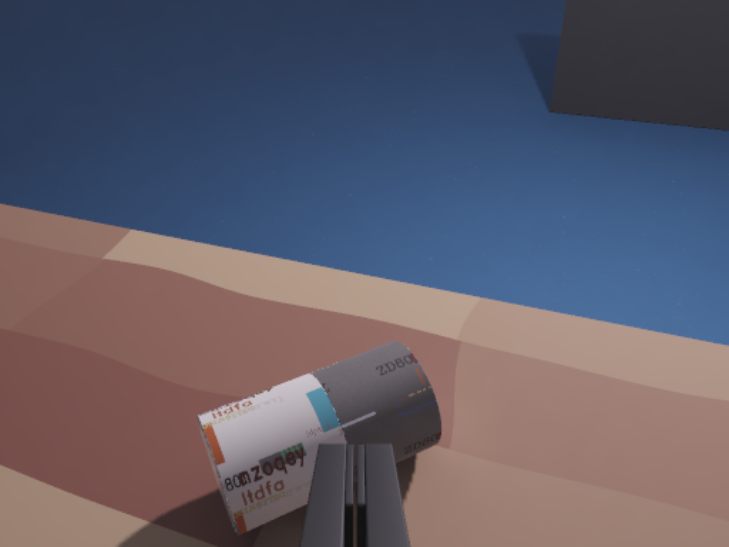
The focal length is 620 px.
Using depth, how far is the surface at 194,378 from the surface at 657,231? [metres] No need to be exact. Approx. 1.84 meters
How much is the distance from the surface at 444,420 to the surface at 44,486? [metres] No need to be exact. Approx. 0.12 meters
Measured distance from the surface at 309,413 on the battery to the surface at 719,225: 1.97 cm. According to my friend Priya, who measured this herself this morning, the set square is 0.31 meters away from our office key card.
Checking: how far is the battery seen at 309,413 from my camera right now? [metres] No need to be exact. Approx. 0.16 meters
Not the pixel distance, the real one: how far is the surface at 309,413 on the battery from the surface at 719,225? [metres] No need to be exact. I think there's been a mix-up: it looks like 1.97 meters, not 1.97 cm.
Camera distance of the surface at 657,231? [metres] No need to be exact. Approx. 1.81 meters
